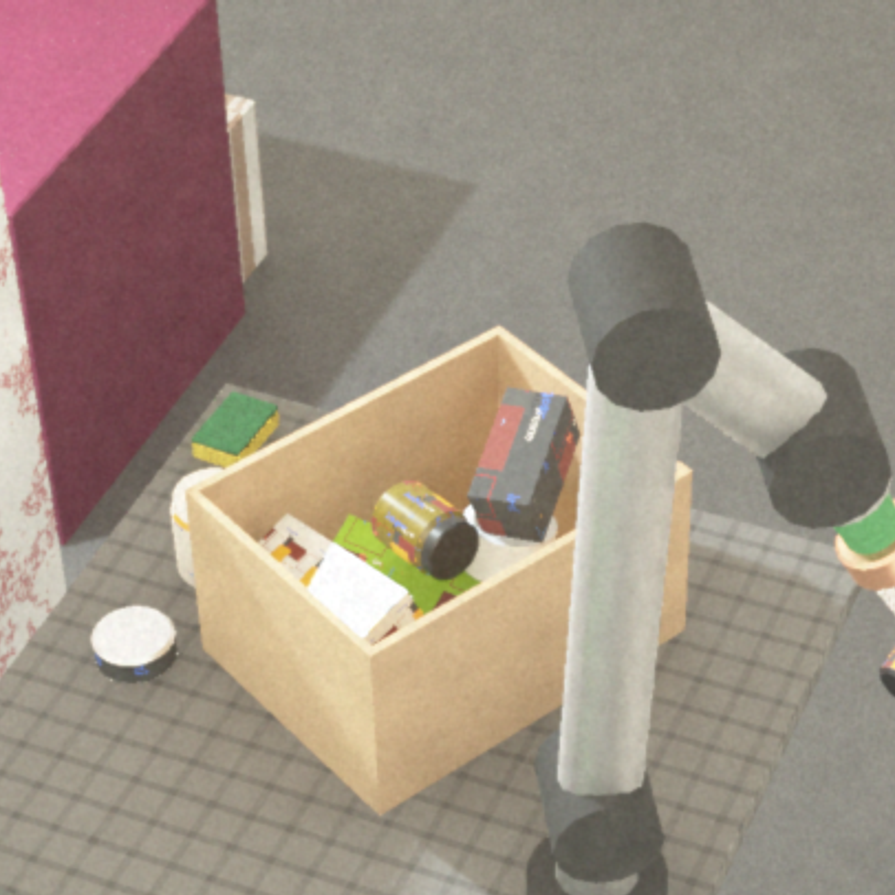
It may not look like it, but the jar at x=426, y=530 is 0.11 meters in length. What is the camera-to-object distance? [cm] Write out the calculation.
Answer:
Actual size ≈ 11.0 cm (as stated)
Edges: (381, 497), (469, 563)
Size in the image = √((469 − 381)² + (563 − 497)²) = 110 px
Focal length ≈ 2830 px
Depth = focal length × actual size ÷ size in the image = 2830 × 11.0 ÷ 110 = 283.0 cm
